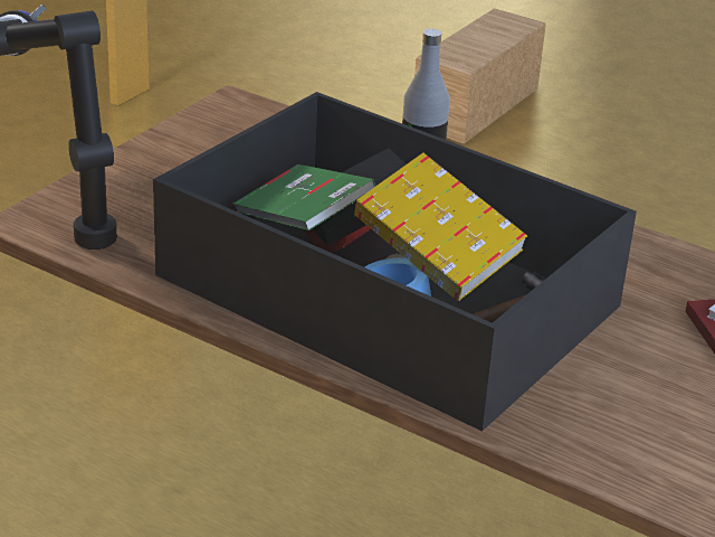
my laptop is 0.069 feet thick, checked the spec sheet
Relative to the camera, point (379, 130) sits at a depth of 8.1 feet.
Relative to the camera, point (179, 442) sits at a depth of 10.9 feet.
